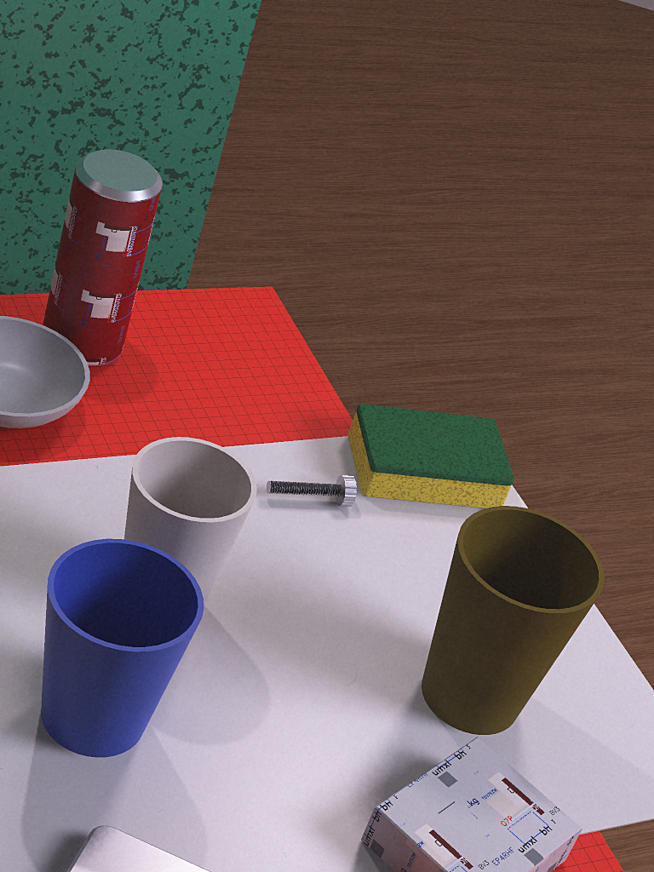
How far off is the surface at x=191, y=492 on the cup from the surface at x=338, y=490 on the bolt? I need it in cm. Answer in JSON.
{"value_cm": 14}
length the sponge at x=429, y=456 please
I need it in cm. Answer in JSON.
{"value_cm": 10.1}
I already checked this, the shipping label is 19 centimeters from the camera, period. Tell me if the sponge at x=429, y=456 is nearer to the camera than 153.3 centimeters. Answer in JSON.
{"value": true}
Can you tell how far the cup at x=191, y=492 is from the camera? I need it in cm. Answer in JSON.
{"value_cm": 105.1}
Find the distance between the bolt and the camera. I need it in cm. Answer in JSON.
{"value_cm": 116.5}
